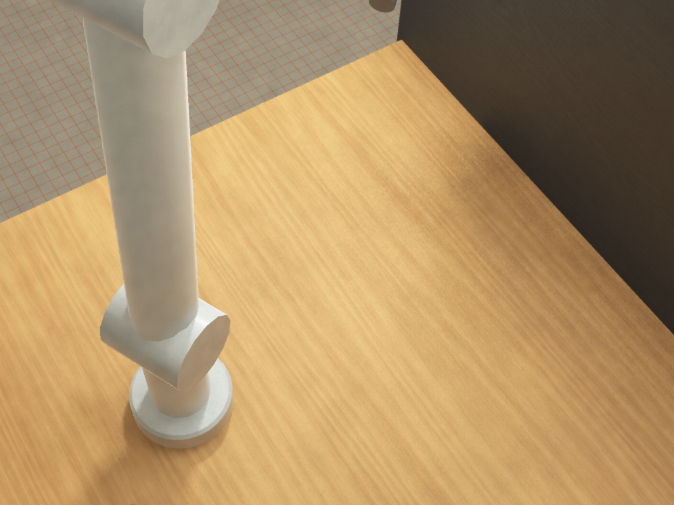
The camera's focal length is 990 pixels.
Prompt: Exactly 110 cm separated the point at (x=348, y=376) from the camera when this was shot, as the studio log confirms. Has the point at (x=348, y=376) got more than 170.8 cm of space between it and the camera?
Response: No

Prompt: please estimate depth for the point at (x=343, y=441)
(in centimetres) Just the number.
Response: 105.9

